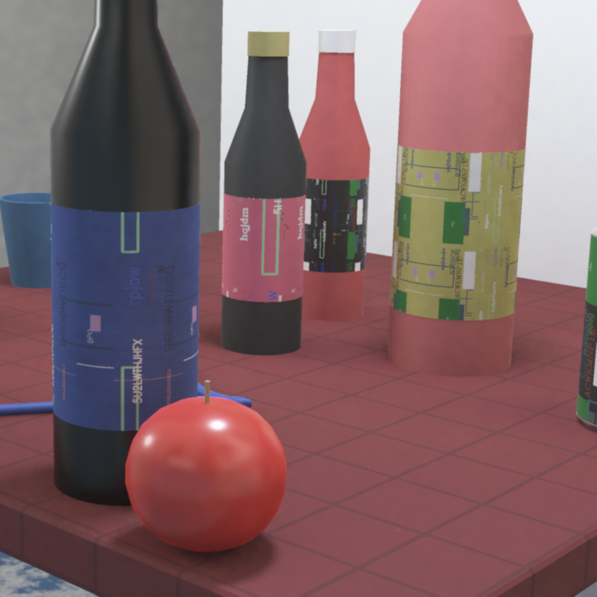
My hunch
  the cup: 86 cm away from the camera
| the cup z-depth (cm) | 114 |
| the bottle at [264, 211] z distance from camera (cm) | 92 |
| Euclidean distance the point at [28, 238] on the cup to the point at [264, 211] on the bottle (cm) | 30 |
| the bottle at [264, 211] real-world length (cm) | 23 |
